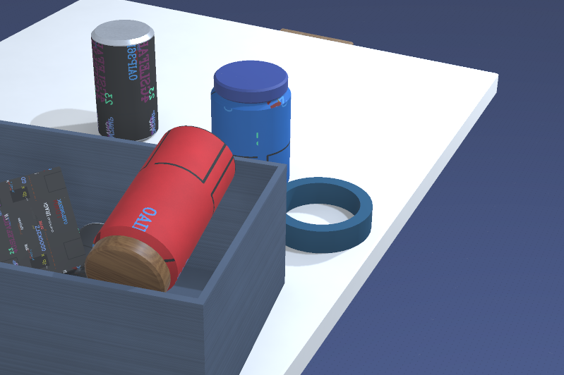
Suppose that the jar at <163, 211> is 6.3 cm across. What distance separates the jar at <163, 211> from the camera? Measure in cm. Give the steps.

True size = 6.3 cm, as given
Edges: (125, 192), (201, 234)
Size in pixels = sqrt((201 - 125)^2 + (234 - 192)^2) = 87 px
Focal length: about 1050 px
Distance = focal length * true size / size in pixels = 1050 * 6.3 / 87 = 76.0 cm
